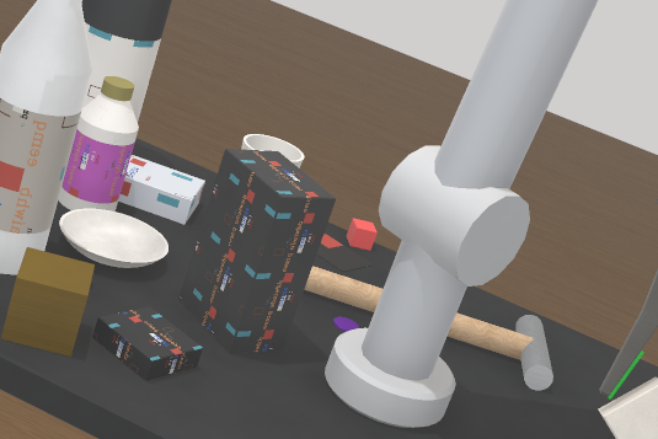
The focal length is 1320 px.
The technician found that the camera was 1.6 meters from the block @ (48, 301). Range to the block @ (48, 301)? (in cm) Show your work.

Depth ≈ 160.0 cm (from the question)
So the depth is 160.0 cm.
